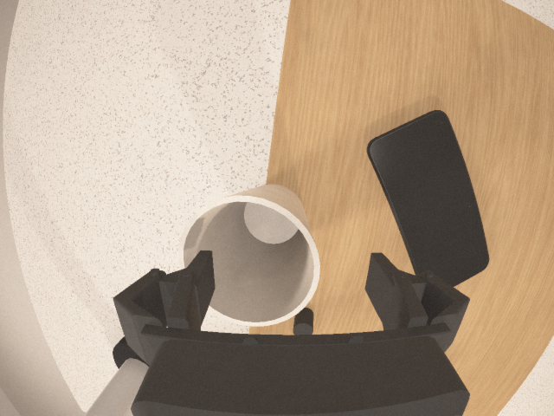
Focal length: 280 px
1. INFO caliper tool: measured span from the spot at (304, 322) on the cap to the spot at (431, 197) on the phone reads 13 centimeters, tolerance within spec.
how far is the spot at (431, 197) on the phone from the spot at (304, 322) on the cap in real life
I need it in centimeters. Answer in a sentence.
It comes to 13 centimeters.
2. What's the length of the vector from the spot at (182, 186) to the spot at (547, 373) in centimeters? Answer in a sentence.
It comes to 50.8 centimeters.
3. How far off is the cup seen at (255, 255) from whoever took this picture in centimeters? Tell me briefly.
Depth: 18.9 centimeters.
